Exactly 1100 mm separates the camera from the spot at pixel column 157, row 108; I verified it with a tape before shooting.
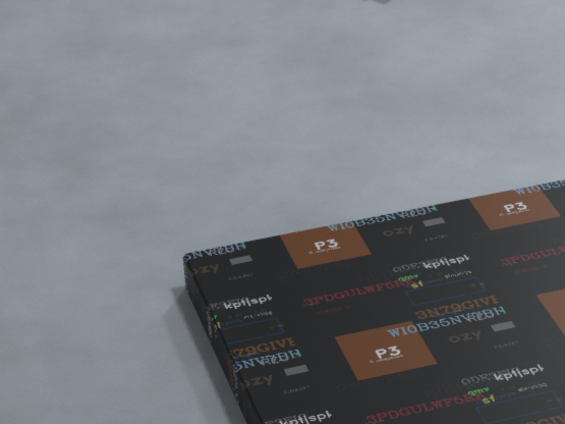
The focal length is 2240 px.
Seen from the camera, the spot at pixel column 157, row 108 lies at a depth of 1100 mm.
